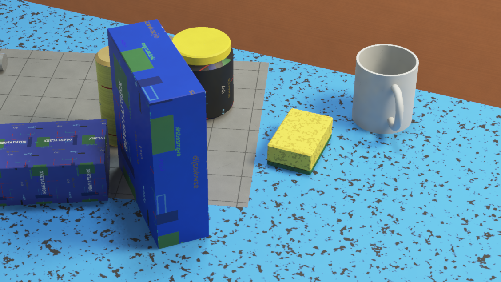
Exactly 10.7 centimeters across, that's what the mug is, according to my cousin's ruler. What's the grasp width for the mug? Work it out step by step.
Real size = 10.7 cm (your figure)
So the width is 10.7 cm.
